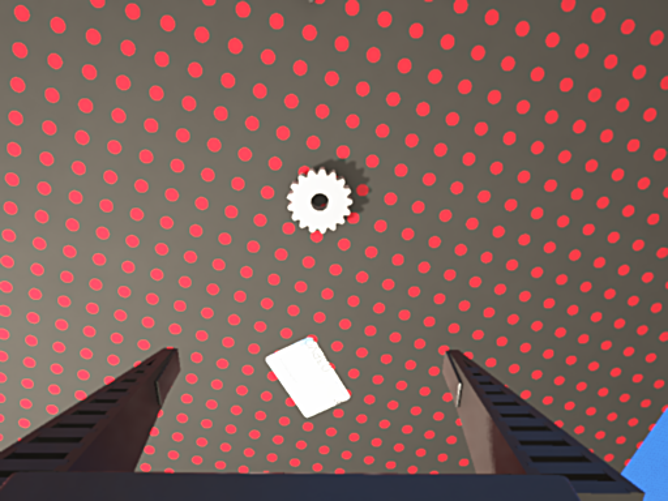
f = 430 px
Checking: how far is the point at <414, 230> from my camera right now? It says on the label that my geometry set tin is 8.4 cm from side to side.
The point at <414, 230> sits about 39.8 cm away.

